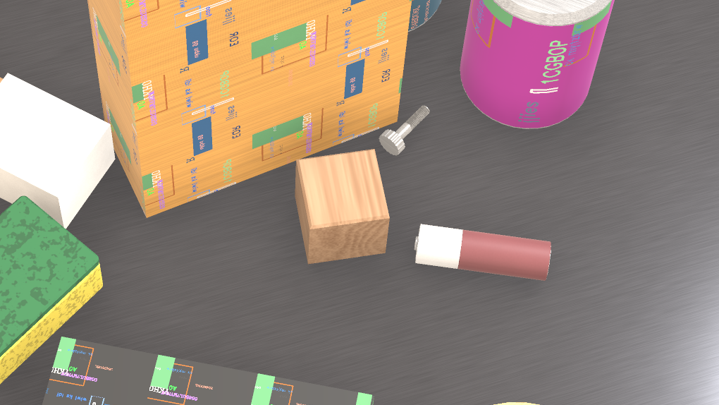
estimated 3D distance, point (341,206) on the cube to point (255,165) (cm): 7
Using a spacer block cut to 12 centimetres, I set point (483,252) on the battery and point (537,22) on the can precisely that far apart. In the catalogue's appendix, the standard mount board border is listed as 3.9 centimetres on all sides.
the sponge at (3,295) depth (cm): 91
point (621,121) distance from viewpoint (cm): 102
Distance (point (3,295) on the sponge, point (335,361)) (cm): 17
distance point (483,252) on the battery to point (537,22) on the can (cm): 12
